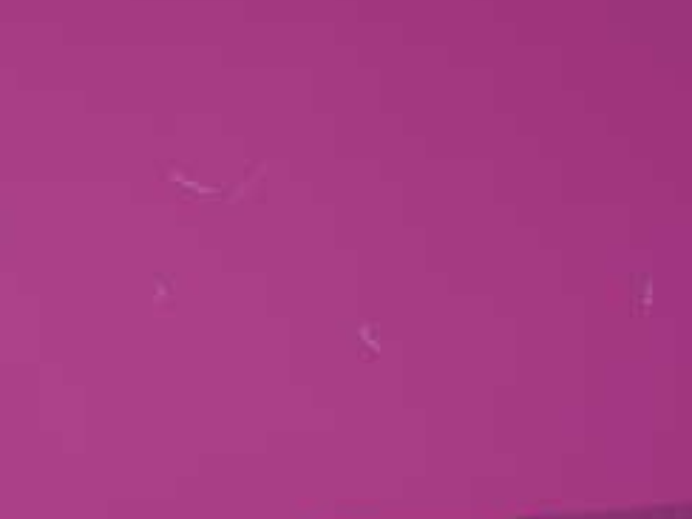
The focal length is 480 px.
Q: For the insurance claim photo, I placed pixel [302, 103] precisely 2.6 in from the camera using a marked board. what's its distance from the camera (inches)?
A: 2.6 in.
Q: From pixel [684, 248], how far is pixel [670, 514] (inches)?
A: 1.8 in.
